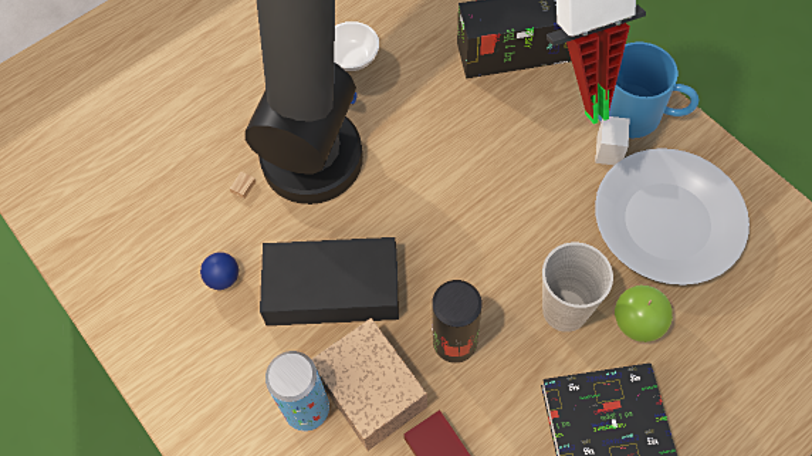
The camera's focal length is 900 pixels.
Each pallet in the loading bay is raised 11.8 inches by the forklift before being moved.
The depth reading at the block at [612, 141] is 45.2 inches.
